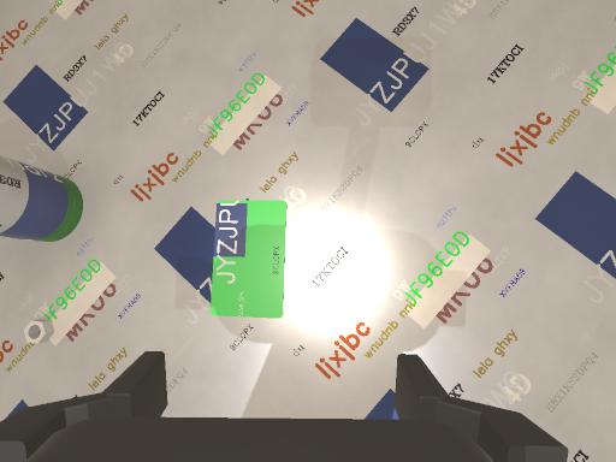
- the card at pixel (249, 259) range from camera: 25.5 centimetres
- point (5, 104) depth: 29.8 centimetres
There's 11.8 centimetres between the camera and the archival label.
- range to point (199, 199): 26.6 centimetres
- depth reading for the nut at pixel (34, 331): 26.5 centimetres
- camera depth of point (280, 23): 27.7 centimetres
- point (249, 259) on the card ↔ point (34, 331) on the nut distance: 17.6 centimetres
